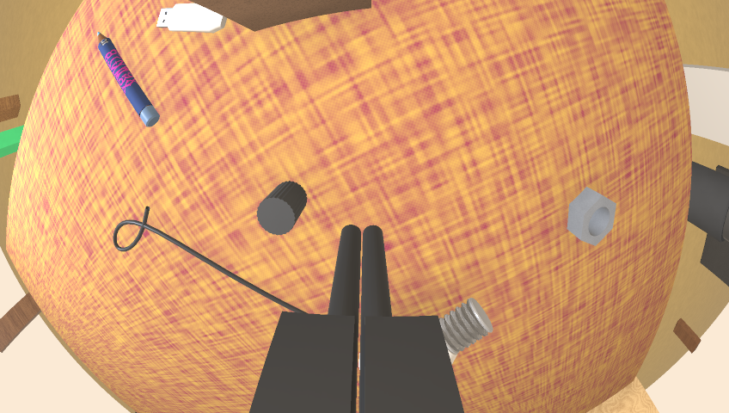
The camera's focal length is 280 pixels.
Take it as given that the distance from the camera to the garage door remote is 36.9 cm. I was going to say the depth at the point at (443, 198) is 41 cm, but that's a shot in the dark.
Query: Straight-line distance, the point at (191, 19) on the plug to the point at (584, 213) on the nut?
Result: ~25.2 cm.
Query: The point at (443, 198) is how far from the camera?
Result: ~14.7 cm.
